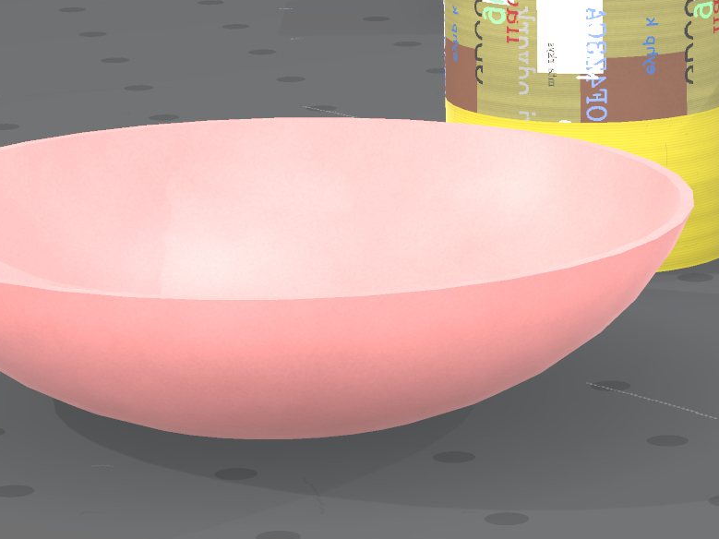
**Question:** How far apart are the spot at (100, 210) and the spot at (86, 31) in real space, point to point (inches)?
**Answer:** 15.8

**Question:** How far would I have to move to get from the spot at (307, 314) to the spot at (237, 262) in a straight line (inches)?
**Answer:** 6.4

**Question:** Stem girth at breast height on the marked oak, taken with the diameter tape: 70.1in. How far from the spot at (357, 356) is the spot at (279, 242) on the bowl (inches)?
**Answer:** 6.3

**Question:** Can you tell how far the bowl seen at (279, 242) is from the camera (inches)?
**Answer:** 42.5

